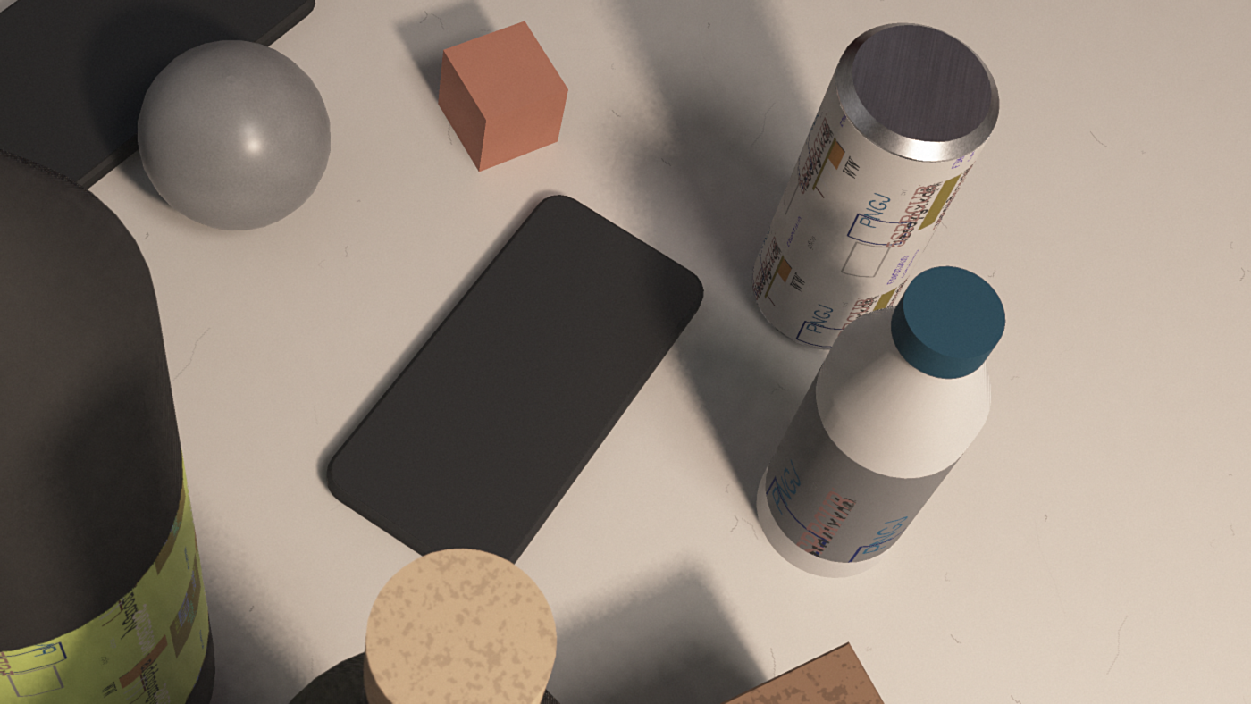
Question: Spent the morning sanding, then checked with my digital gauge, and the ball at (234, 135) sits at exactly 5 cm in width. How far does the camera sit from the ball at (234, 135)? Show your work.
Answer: Actual size = 5.0 cm (as stated)
Endpoints: (138, 135), (330, 135)
Size in the image = 330 - 138 = 192 px
Focal length: about 1790 px
Depth = focal length * actual size / size in the image = 1790 * 5.0 / 192 = 46.6 cm
